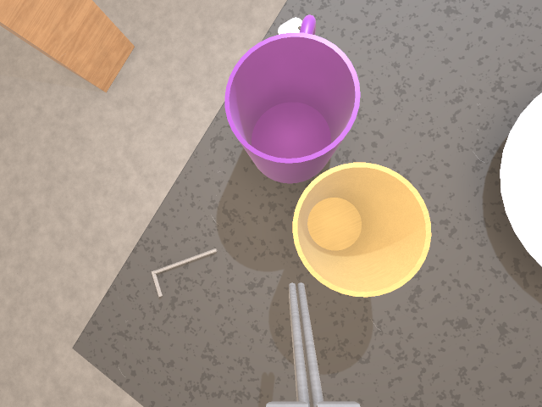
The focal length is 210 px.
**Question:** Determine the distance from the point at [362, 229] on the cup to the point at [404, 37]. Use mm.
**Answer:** 197

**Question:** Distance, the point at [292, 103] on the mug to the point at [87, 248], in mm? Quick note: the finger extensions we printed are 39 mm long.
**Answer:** 1361

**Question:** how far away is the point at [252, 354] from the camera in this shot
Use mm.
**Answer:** 201

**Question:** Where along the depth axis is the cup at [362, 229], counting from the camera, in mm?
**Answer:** 193

